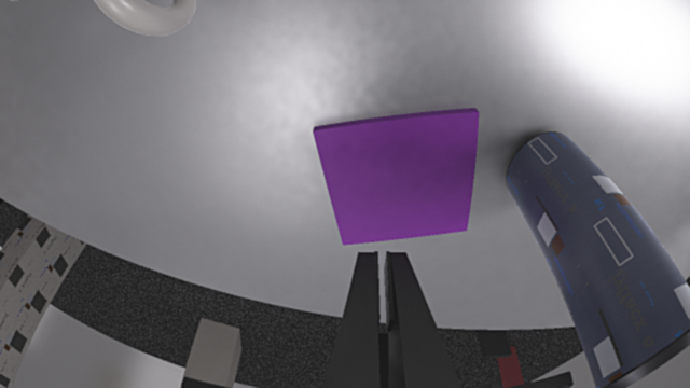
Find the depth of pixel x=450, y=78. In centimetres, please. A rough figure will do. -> It's 13 cm away.
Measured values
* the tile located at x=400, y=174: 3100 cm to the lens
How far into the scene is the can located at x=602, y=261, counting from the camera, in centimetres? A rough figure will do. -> It's about 8 cm away.
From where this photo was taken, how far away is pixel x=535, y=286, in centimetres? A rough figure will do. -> Maybe 24 cm.
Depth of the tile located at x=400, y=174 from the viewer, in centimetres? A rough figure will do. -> About 15 cm, going by the photo. Is 3100 cm a typo?
